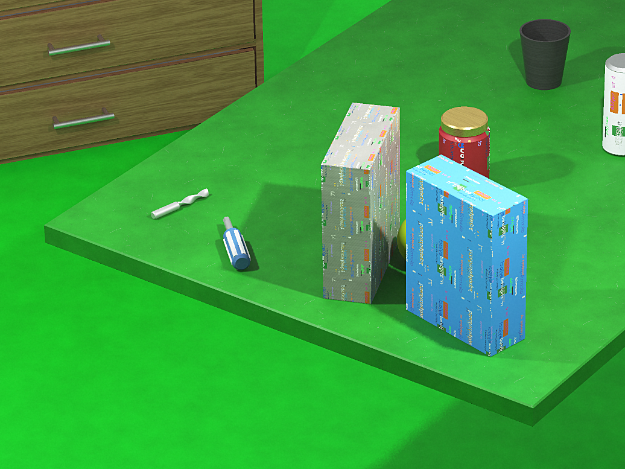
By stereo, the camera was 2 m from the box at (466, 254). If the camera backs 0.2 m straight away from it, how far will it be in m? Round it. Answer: 2.2 m
